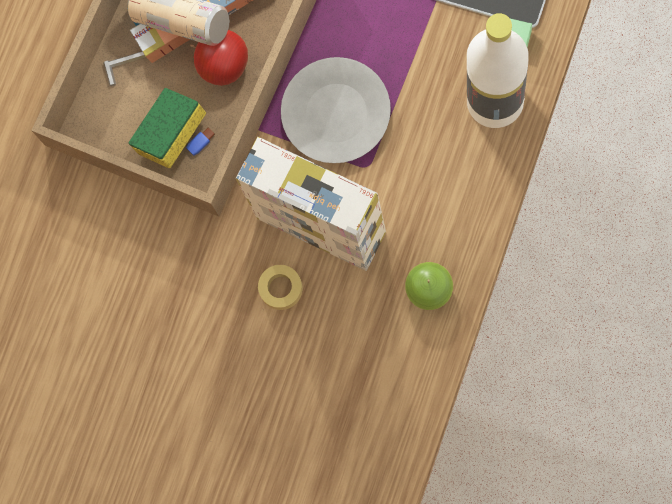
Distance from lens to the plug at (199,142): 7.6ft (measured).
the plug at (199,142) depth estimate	7.6ft.
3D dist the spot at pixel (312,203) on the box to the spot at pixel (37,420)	1.6ft.
